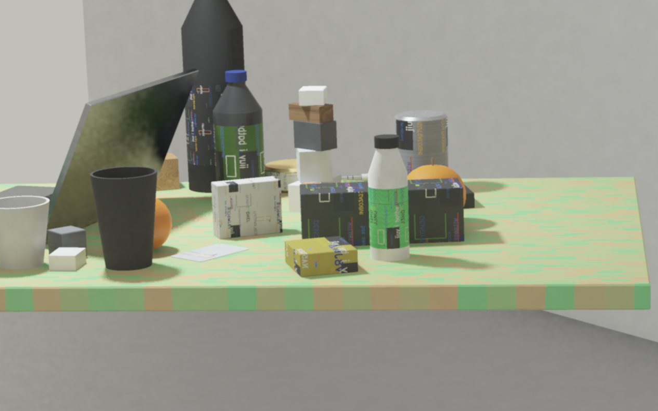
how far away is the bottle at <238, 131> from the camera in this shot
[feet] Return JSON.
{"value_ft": 9.1}
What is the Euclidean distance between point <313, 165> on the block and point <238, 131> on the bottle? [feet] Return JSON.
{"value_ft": 0.4}
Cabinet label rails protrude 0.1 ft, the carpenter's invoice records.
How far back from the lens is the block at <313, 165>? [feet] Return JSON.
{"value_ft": 8.9}
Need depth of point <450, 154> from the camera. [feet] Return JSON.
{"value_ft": 19.4}
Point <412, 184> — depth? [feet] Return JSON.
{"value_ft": 8.3}
